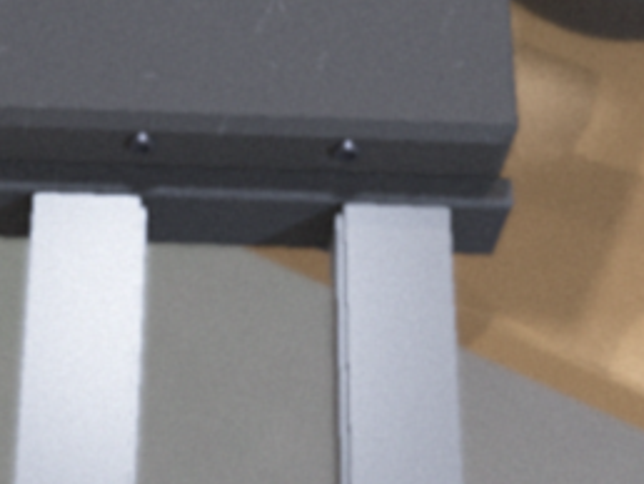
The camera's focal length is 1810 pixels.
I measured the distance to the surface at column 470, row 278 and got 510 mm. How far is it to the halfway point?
255 mm

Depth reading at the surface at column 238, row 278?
1075 mm

